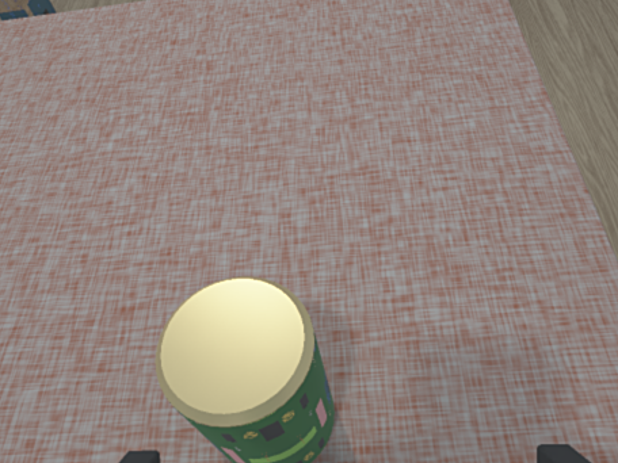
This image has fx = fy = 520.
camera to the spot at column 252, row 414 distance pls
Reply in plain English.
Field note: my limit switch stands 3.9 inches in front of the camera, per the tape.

The spot at column 252, row 414 is at a depth of 8.4 inches.

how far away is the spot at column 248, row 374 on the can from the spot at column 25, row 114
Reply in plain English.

Going straight from the spot at column 248, row 374 on the can to the spot at column 25, row 114 covers 18 inches.

